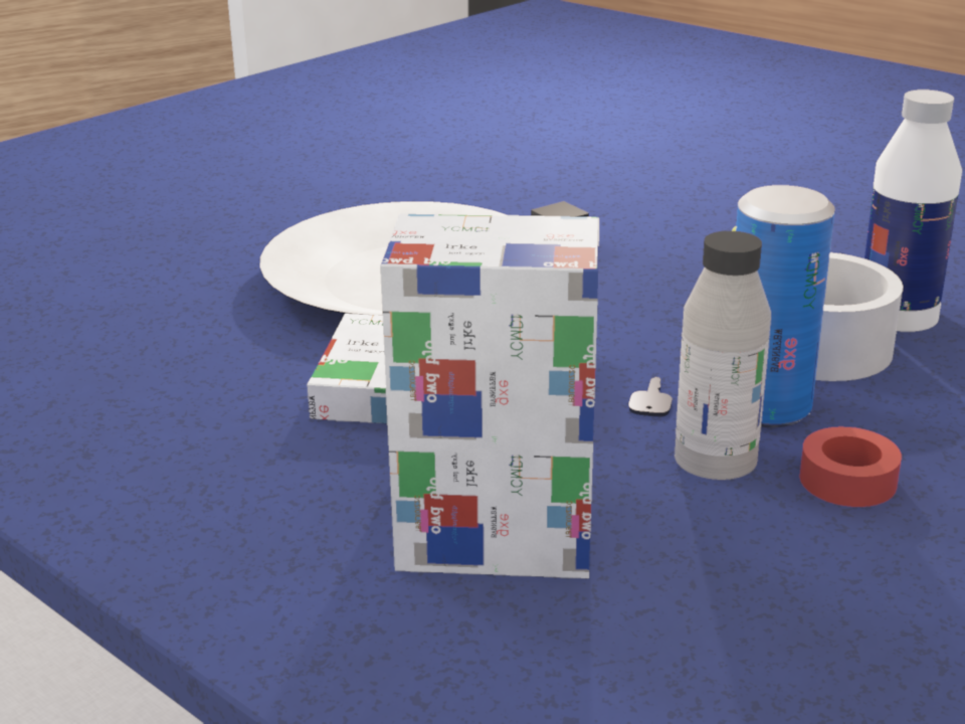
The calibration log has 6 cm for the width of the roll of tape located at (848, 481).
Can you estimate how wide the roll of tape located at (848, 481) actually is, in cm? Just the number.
6

